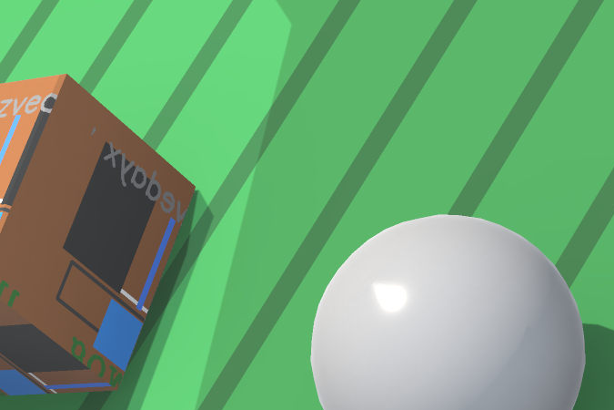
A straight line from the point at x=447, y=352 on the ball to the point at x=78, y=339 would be 0.113 m long.
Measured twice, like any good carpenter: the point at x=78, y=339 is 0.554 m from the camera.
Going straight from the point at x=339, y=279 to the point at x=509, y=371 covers 0.034 m.
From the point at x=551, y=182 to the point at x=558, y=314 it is 0.061 m.
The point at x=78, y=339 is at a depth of 0.554 m.
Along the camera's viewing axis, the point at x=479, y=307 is 0.453 m out.
